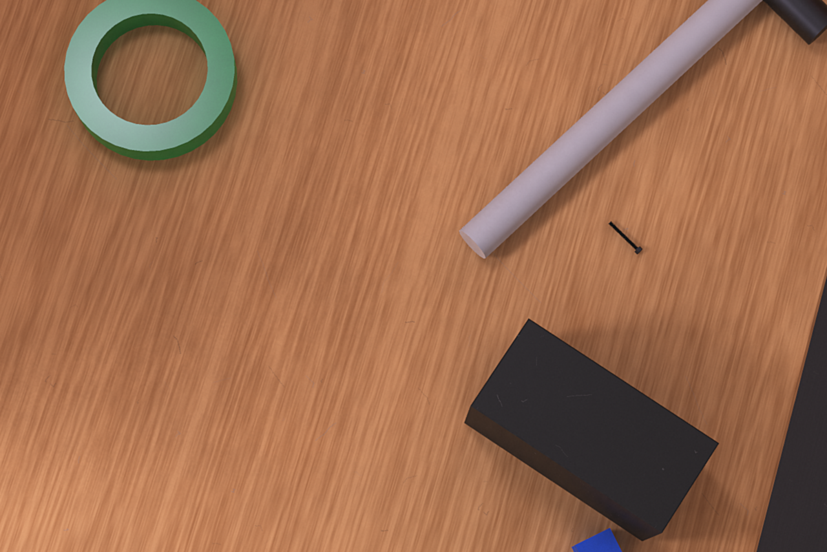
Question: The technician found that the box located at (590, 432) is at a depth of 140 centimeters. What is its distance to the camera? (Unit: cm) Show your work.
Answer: Depth = 140.0 cm (given)
So the depth is 140.0 cm.
